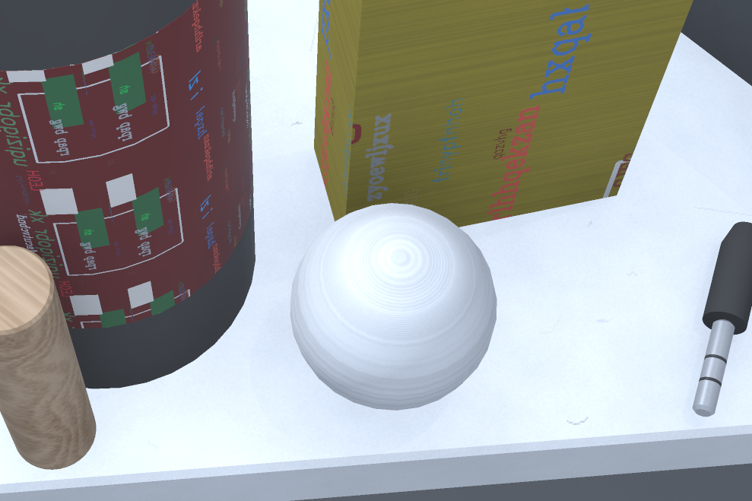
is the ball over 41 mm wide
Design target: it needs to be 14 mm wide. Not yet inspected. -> Yes
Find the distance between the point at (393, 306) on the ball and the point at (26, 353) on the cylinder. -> They're about 94 mm apart.
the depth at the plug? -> 426 mm from the camera.
